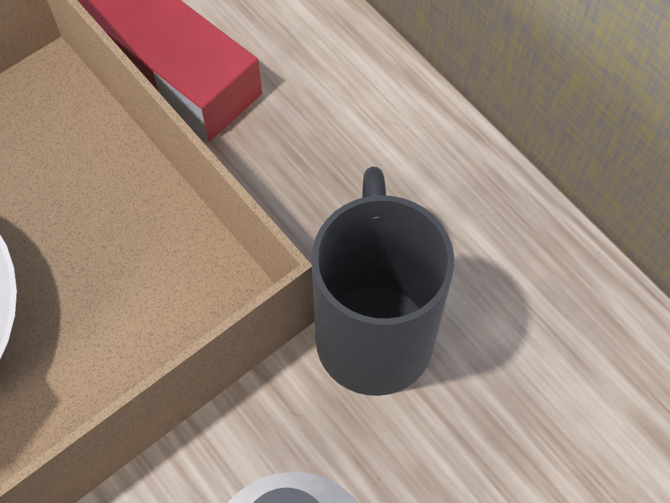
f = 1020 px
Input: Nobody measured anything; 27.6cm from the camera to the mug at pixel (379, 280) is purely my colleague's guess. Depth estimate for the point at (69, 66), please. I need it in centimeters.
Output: 64.5
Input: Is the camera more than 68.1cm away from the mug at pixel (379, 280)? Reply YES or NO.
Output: NO.
